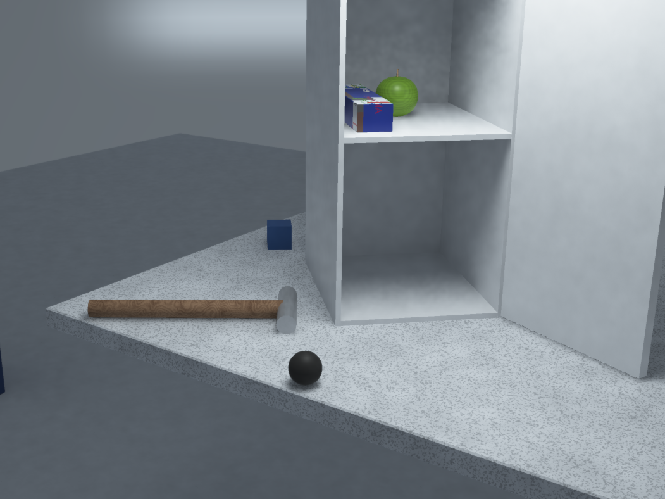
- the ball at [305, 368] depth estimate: 99.1 centimetres
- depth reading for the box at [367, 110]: 112.9 centimetres
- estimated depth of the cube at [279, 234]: 148.5 centimetres
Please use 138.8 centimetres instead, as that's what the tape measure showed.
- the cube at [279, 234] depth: 138.8 centimetres
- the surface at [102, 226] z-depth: 449.7 centimetres
